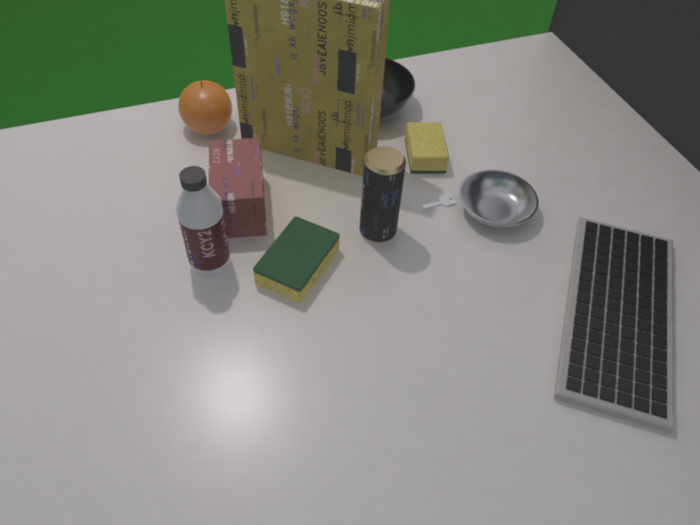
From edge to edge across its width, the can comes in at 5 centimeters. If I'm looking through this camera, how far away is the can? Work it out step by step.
Physical size ≈ 5.0 cm (from the question)
Opposite edges: (361, 192), (401, 195)
Apparent size = sqrt((401 - 361)^2 + (195 - 192)^2) = 40 px
Focal length ≈ 630 px
Depth = focal length * physical size / apparent size = 630 * 5.0 / 40 = 78.8 cm
